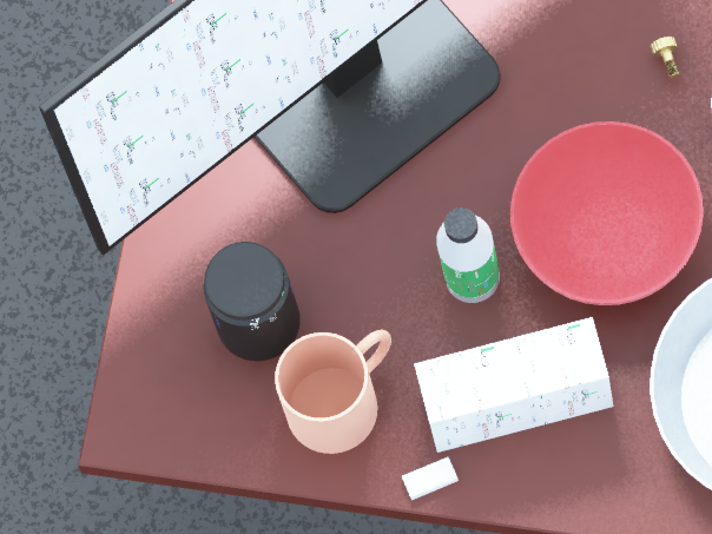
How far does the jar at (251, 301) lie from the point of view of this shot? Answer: I'd estimate 5.03 meters.
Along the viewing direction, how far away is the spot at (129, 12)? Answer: Close to 6.03 meters.
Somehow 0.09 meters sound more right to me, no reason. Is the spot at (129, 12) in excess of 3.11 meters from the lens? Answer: yes
